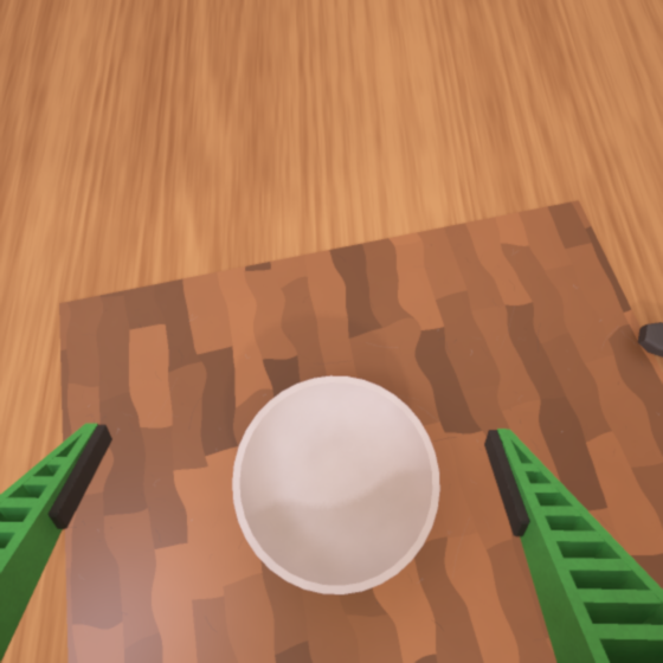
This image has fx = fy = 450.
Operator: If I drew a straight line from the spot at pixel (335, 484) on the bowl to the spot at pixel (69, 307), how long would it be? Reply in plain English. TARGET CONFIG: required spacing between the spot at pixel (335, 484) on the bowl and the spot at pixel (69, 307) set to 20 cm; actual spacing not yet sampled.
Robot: Estimated: 17 cm.
